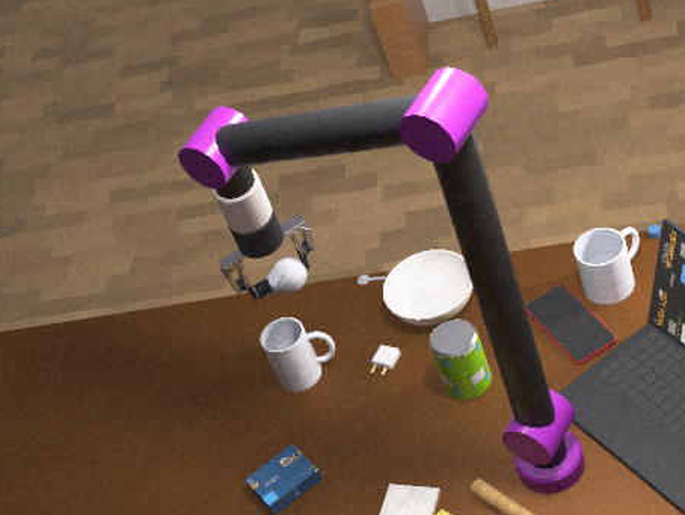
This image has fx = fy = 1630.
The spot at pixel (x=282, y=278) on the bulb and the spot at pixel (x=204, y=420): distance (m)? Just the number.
0.38
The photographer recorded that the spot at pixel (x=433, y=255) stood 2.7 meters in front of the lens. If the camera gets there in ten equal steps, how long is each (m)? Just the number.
0.27
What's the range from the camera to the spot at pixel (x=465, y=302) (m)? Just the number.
2.61
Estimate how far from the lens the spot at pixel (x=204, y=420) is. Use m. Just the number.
2.65
